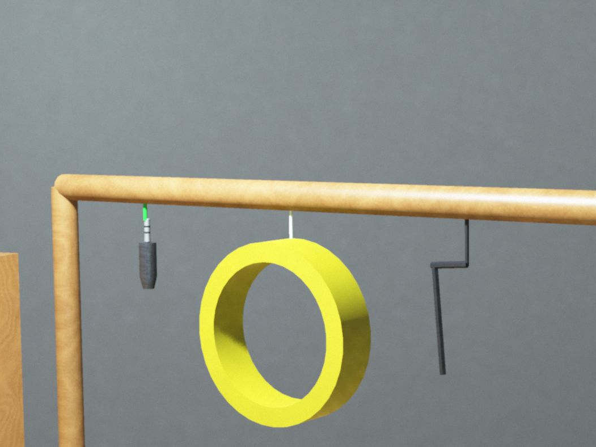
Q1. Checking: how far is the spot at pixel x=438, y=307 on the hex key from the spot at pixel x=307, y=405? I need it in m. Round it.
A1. 0.09 metres

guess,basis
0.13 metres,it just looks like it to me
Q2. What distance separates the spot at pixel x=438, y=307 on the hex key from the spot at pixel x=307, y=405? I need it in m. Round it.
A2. 0.09 metres

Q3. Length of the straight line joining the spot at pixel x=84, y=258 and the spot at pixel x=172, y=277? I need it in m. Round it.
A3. 0.24 metres

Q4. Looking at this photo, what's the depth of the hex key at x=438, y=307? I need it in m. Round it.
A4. 0.68 metres

